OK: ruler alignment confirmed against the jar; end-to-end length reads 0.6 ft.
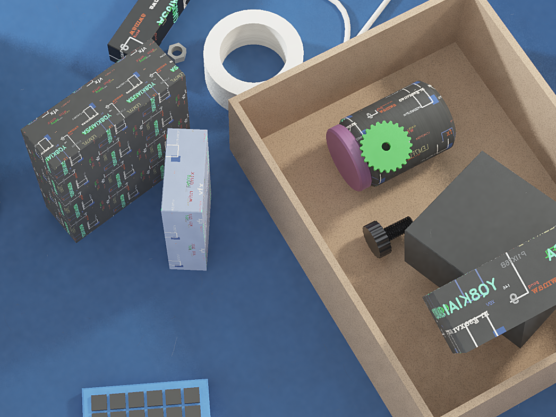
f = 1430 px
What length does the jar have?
0.6 ft.

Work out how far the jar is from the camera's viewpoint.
6.6 ft.

